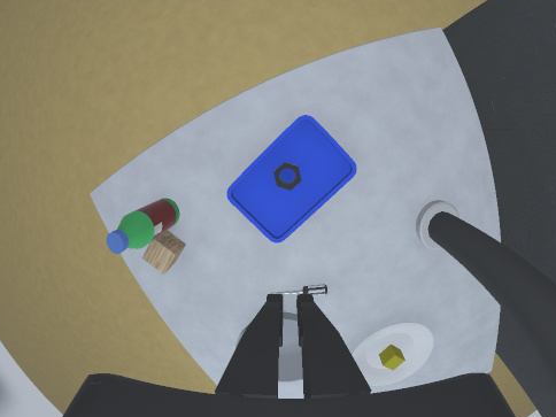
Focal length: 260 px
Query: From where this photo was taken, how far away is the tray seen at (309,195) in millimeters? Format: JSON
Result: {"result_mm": 416}
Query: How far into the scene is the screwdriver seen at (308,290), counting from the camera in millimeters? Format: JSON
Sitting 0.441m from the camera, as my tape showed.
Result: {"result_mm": 441}
